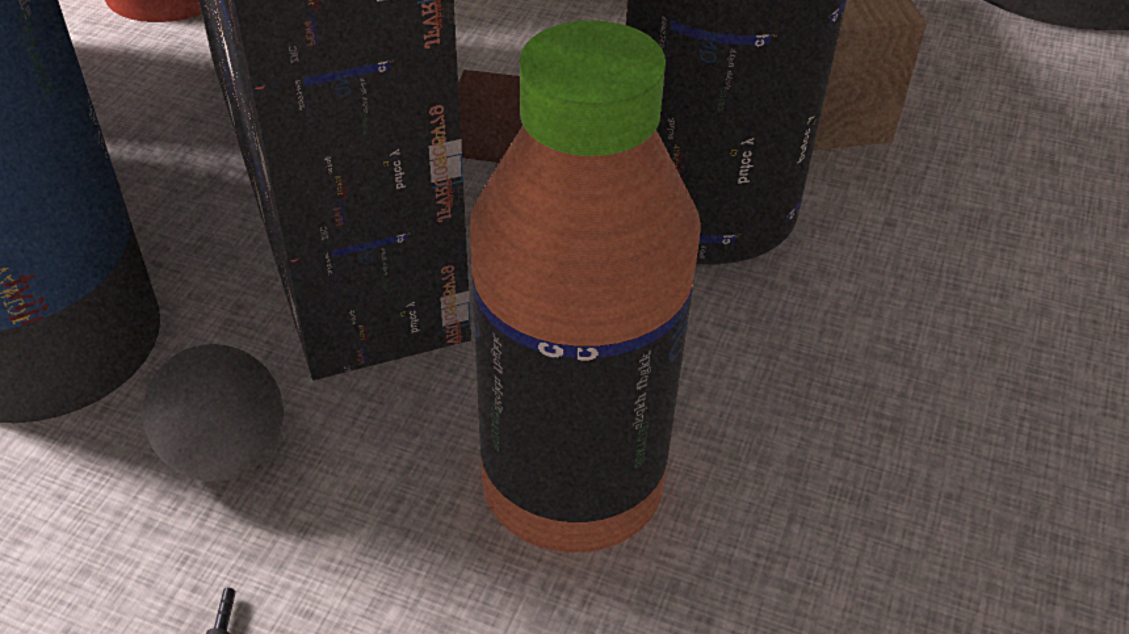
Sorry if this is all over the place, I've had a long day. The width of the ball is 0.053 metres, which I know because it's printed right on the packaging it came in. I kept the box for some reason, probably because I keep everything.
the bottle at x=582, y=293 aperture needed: 0.071 metres
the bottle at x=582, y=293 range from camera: 0.357 metres
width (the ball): 0.053 metres
